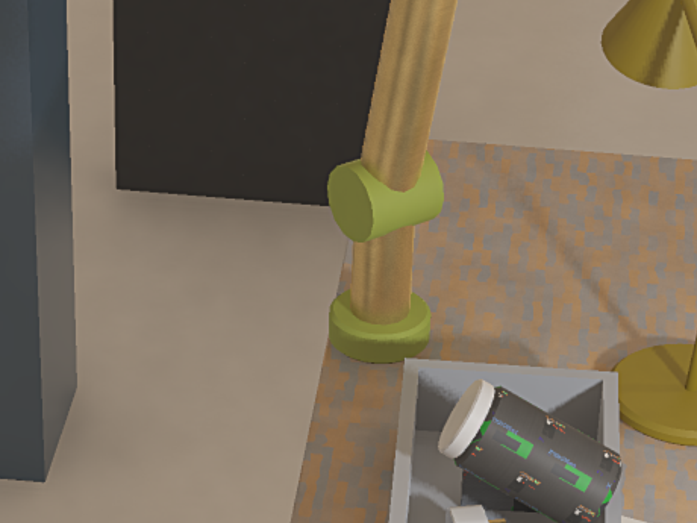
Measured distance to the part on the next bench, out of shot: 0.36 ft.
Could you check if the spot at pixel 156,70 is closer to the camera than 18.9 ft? yes
